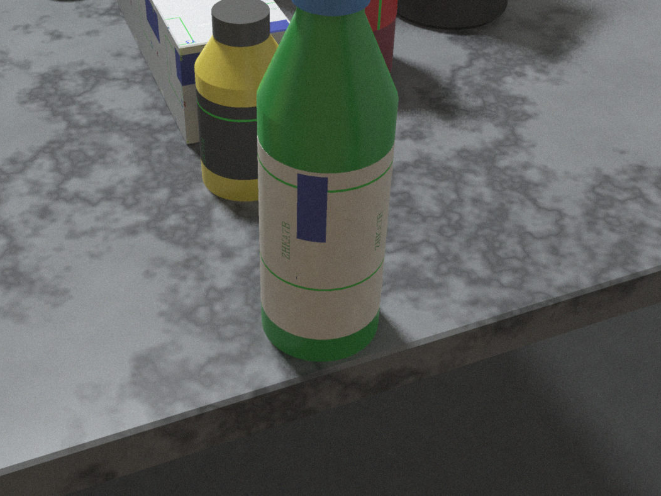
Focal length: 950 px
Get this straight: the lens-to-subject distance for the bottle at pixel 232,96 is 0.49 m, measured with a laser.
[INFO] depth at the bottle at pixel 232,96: 0.49 m
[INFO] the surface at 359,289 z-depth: 0.42 m
